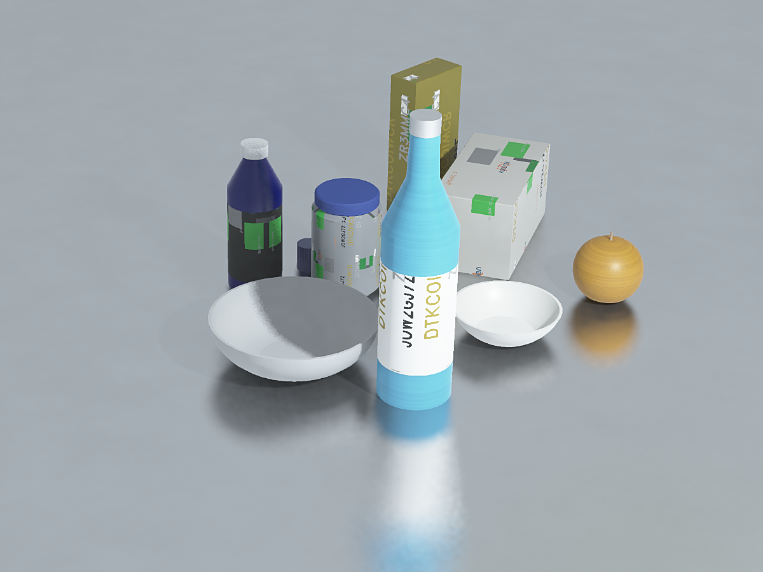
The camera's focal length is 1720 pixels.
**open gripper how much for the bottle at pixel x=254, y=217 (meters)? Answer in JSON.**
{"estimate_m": 0.06}

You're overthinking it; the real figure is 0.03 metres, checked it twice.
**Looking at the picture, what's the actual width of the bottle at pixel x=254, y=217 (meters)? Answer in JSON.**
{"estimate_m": 0.03}

